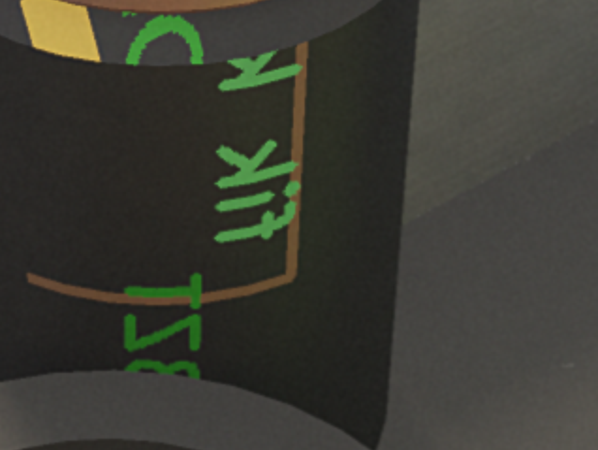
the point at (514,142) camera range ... 0.548 m.
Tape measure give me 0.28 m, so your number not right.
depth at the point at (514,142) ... 0.28 m.
